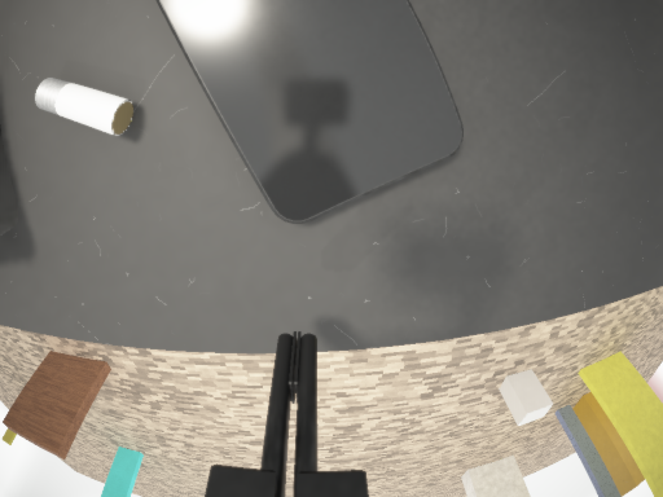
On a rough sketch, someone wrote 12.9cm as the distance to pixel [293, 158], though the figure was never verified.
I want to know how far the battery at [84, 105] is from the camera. 7.3cm.
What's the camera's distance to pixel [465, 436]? 170.6cm.
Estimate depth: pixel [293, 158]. 9.5cm.
